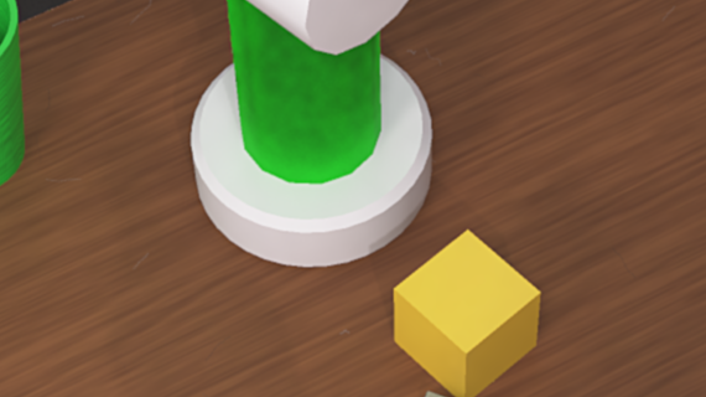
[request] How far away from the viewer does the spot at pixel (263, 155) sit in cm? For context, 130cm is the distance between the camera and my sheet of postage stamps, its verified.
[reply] ~98cm
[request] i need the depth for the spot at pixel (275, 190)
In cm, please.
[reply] ~98cm
